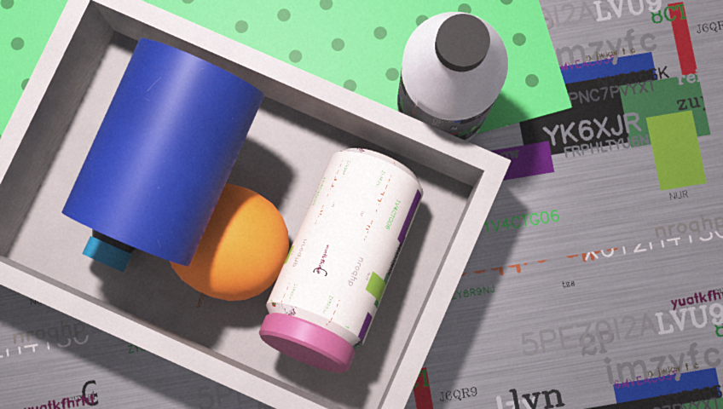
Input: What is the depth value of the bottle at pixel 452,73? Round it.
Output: 0.65 m
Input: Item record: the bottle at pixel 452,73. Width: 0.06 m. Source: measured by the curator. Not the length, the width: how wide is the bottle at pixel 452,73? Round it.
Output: 0.06 m
